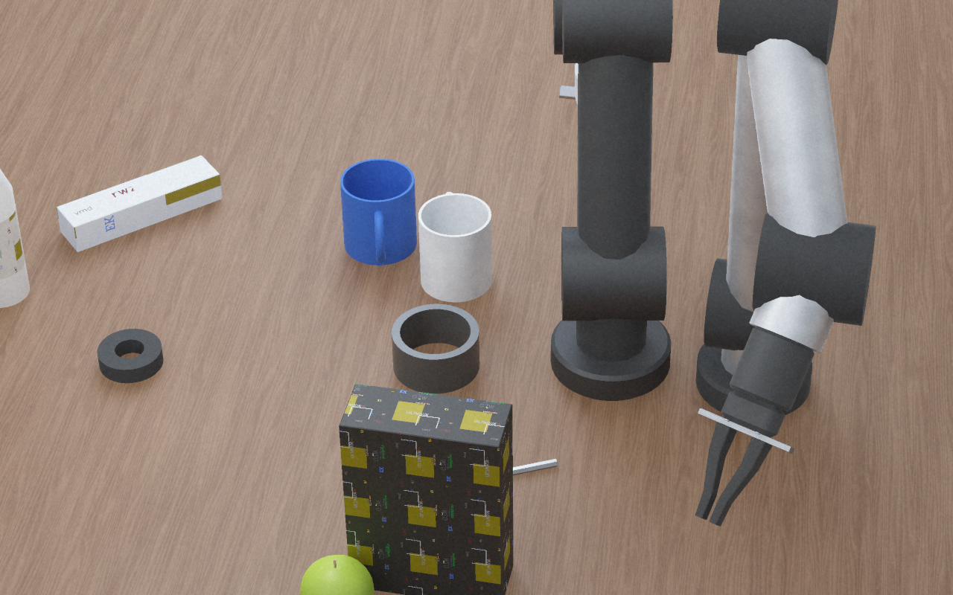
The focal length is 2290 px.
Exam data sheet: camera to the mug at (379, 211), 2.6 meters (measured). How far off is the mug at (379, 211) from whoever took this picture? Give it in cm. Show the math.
Depth = 260.0 cm (from the question)
There's nothing to calculate: the depth is 260.0 cm.
